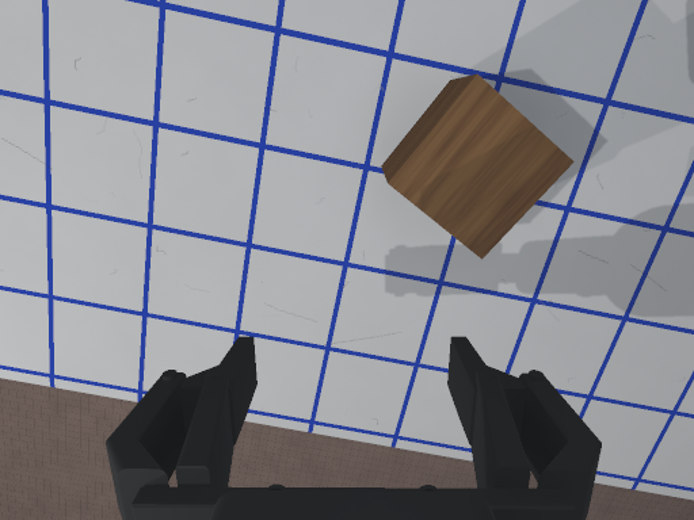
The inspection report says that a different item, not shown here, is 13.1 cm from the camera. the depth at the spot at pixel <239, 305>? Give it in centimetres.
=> ~27 cm
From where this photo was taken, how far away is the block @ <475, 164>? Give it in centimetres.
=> ~18.7 cm
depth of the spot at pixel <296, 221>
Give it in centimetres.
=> ~25.2 cm
